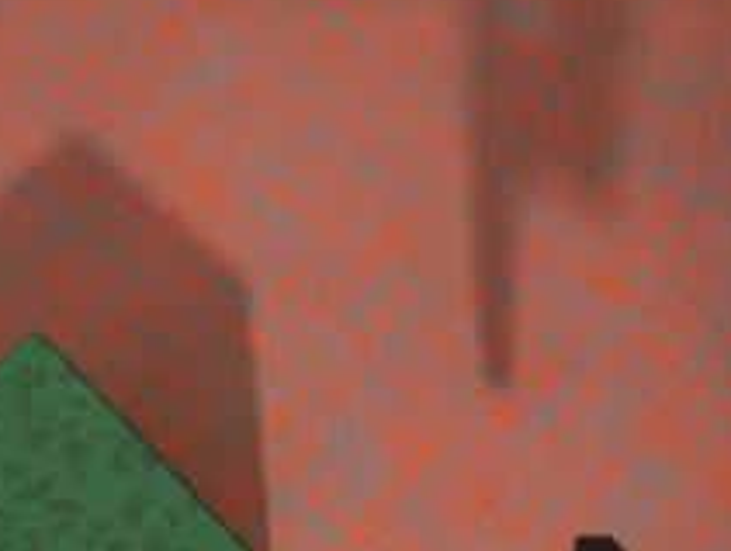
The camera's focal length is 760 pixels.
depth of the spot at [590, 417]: 161 mm
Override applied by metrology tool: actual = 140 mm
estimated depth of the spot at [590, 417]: 140 mm
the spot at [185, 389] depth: 136 mm
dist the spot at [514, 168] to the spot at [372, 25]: 46 mm
